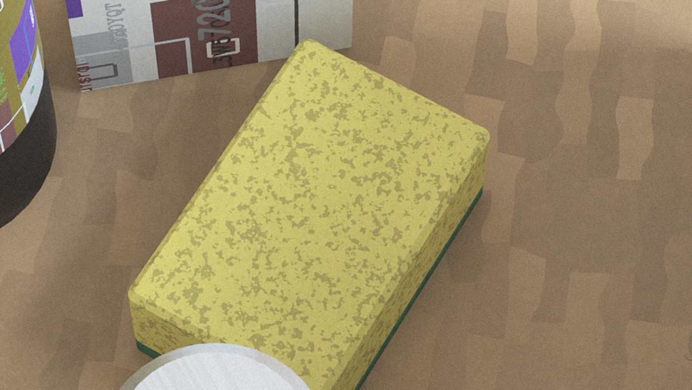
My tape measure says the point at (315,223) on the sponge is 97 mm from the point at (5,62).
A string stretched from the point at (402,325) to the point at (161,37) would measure 111 mm.
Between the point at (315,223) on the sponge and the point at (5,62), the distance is 97 mm.
